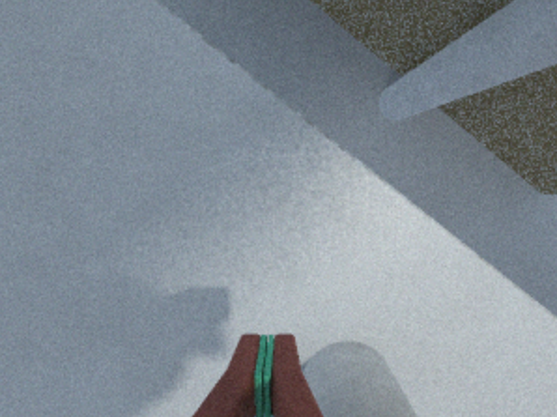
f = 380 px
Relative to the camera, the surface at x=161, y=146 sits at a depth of 25.2 cm.
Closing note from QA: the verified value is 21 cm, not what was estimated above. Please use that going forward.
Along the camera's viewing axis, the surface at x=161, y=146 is 21 cm out.
